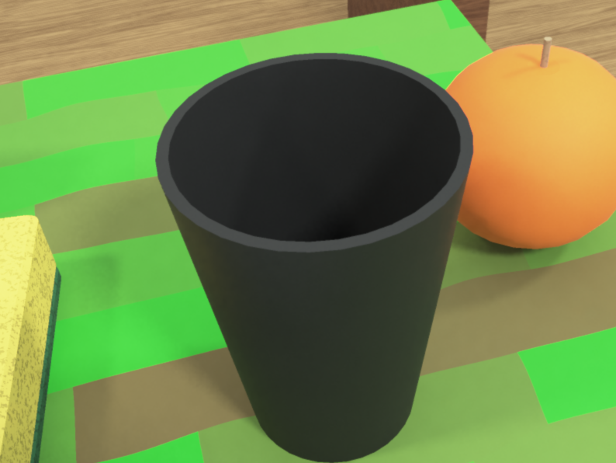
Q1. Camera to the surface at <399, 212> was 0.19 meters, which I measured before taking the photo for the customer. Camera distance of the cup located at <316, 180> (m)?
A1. about 0.194 meters

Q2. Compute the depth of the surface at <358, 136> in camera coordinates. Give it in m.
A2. about 0.185 meters

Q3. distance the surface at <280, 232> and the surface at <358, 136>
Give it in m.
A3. about 0.032 meters

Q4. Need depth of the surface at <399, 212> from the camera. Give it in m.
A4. 0.19 meters

